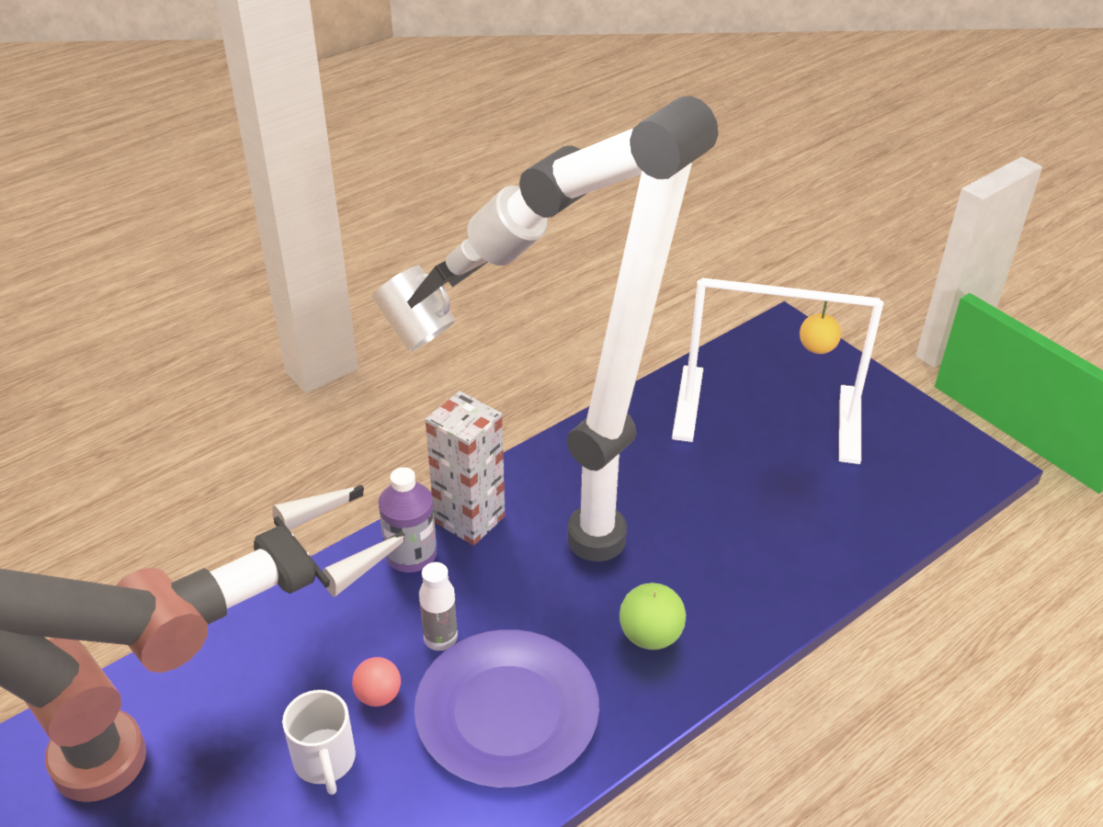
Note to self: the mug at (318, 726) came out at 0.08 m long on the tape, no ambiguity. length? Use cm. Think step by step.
Physical span ≈ 8.0 cm (from the question)
So the length is 8.0 cm.
